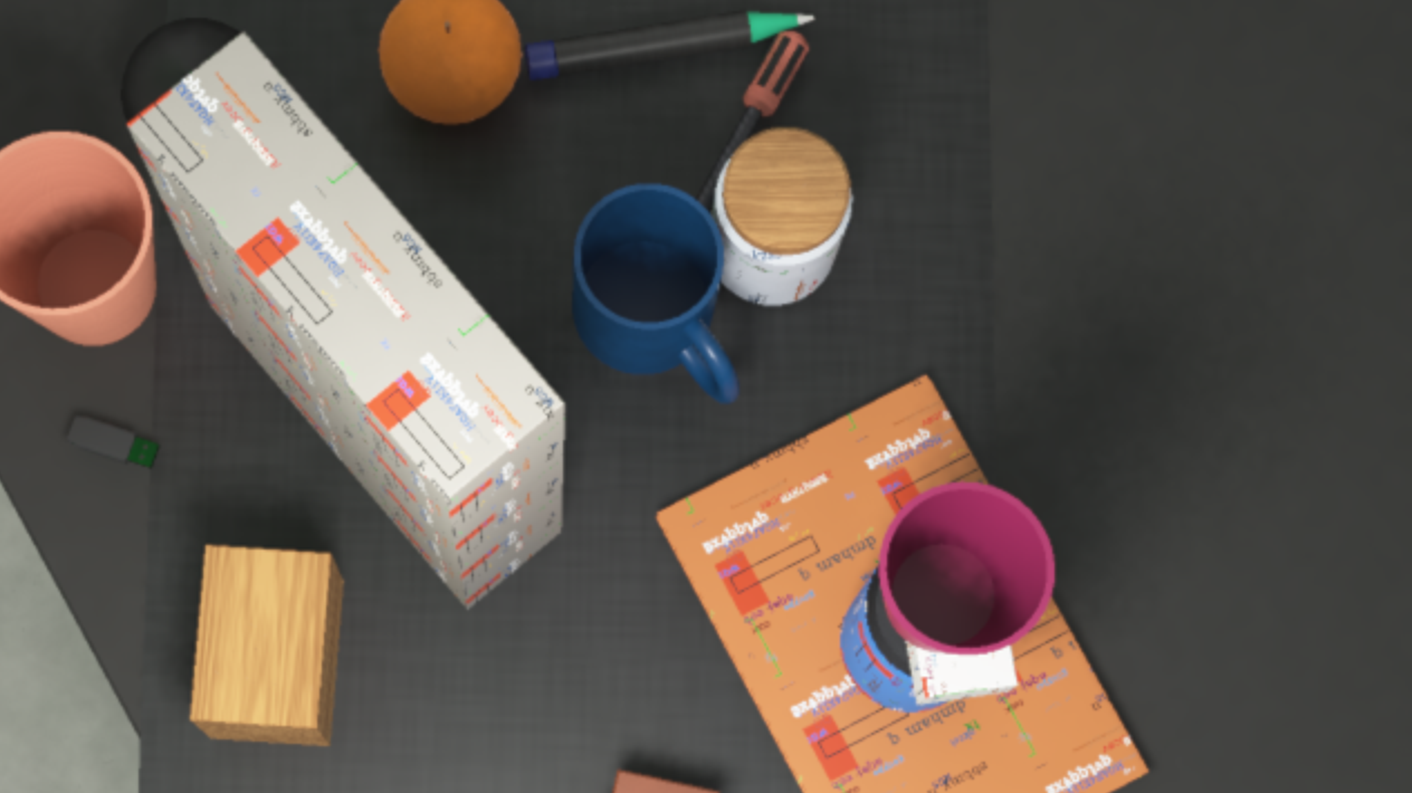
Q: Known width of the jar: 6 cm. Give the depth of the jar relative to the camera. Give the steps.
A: Actual size = 6.0 cm (your figure)
Edge pixels: (715, 200), (843, 232)
Apparent size = √((843 − 715)² + (232 − 200)²) = 132 px
Focal length ≈ 2950 px
Depth = focal length × actual size / apparent size = 2950 × 6.0 / 132 = 134.1 cm
